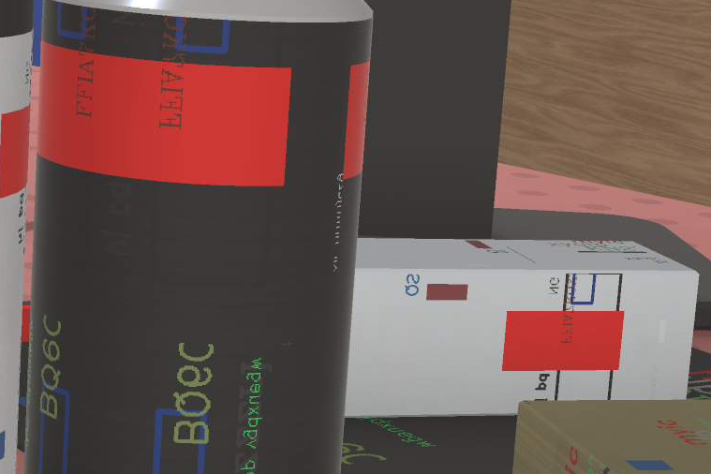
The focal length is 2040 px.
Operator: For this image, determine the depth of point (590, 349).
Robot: 56.6 cm
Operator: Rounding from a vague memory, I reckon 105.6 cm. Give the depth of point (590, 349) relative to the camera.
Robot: 56.6 cm
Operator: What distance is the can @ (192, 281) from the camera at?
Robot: 38.7 cm
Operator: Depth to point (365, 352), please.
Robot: 54.6 cm
